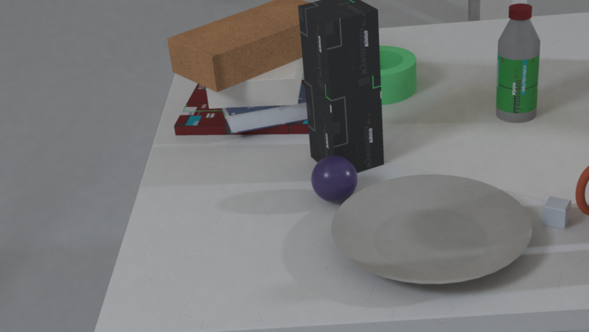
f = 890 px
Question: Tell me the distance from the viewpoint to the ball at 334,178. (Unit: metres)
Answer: about 1.051 metres

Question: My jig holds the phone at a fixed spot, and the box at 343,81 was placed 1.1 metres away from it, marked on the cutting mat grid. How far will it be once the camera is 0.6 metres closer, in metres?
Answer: 0.5 metres

